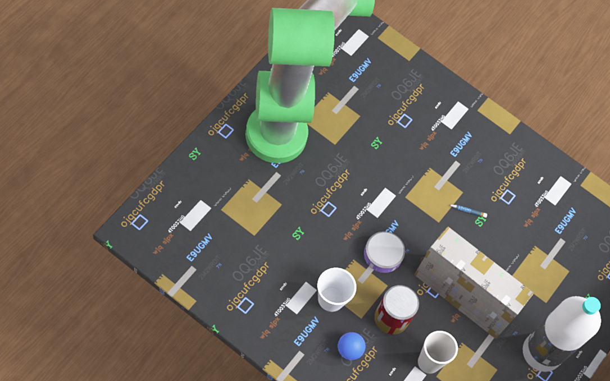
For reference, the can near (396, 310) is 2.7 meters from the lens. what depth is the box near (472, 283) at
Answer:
That's 2.7 meters.
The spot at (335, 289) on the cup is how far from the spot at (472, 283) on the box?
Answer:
I get 0.33 meters.
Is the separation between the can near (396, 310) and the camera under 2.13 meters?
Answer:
No
